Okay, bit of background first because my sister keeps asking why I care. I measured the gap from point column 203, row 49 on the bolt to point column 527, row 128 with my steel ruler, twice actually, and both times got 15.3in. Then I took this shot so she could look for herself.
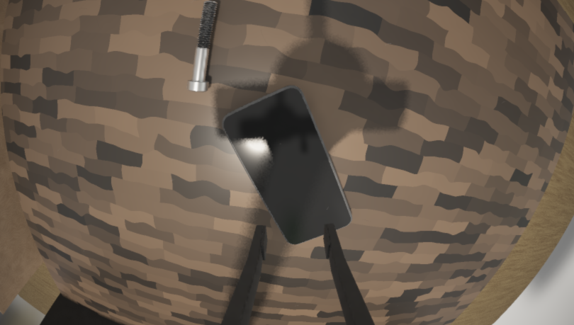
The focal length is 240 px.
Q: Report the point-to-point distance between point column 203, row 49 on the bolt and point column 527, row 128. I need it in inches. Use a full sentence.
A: The direct distance between point column 203, row 49 on the bolt and point column 527, row 128 works out to 15.3in.
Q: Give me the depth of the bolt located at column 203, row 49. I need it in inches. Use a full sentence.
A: The camera is separated from the bolt located at column 203, row 49 by 6.5in.
